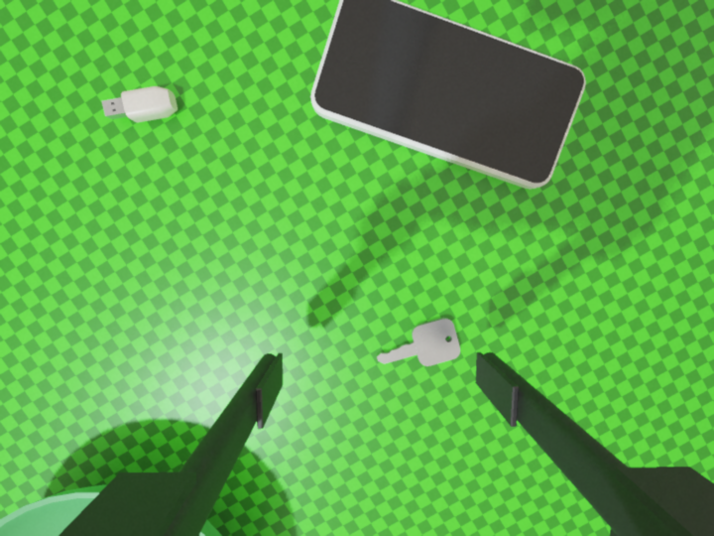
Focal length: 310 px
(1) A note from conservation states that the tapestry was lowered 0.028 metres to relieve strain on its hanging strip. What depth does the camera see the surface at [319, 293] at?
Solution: 0.188 metres
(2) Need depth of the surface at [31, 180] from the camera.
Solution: 0.18 metres
